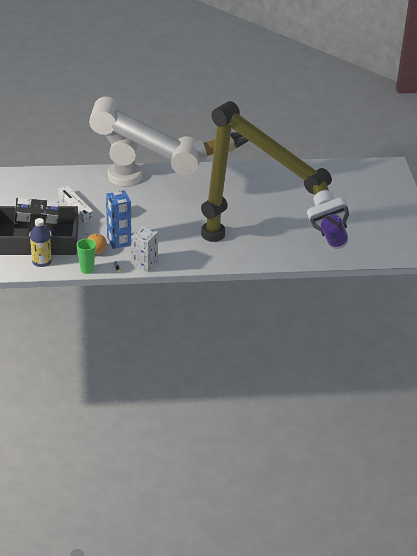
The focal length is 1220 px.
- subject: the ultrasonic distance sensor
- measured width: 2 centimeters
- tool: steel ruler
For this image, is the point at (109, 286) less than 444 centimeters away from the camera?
no
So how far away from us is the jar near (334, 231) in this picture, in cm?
Maybe 403 centimeters.
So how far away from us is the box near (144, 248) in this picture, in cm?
It's roughly 427 centimeters from the lens.
